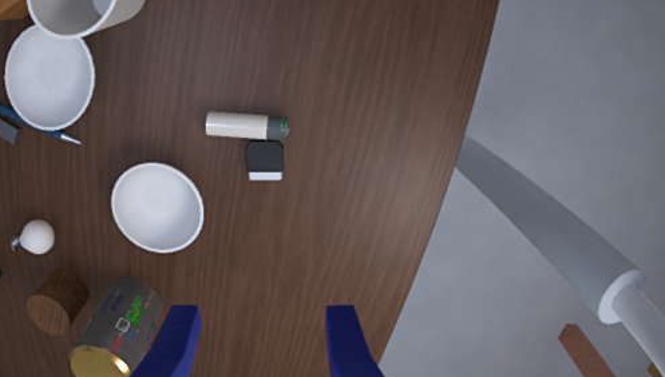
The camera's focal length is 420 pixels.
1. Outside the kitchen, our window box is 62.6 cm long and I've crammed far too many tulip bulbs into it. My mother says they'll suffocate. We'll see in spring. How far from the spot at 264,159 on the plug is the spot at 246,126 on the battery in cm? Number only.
3.7
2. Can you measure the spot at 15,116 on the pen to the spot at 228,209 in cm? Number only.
24.2
